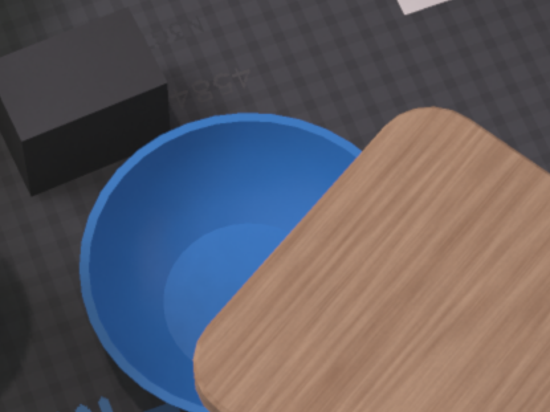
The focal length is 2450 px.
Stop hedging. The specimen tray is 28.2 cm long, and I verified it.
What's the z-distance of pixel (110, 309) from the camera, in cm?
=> 79.5
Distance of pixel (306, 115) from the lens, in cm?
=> 85.2
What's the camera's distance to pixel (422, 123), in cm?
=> 52.2
